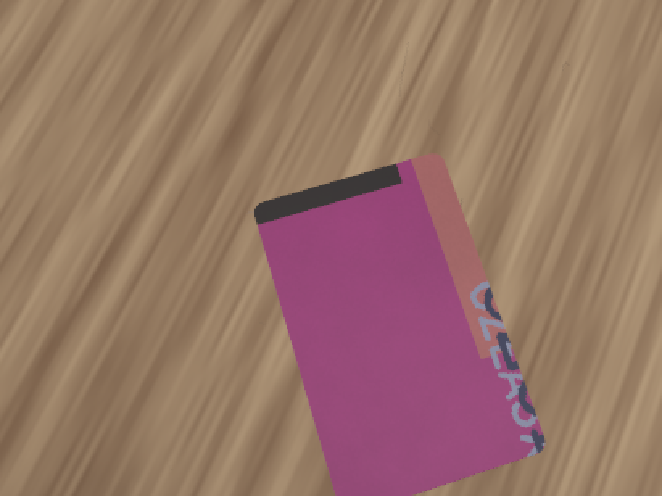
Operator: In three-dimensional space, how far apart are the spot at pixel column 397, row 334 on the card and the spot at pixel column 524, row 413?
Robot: about 3.8 cm
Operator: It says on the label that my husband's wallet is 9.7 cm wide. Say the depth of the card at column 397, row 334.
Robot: about 22 cm
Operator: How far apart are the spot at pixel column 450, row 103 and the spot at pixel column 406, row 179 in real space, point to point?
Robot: about 2.7 cm
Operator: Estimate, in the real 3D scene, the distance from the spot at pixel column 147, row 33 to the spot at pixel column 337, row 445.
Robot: about 13.1 cm
